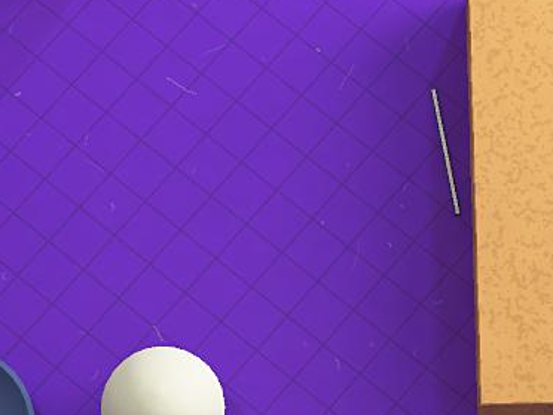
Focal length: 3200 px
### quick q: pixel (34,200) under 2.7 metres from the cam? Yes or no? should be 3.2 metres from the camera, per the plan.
Yes.

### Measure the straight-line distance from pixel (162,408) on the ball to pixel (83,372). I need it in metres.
0.1 metres.

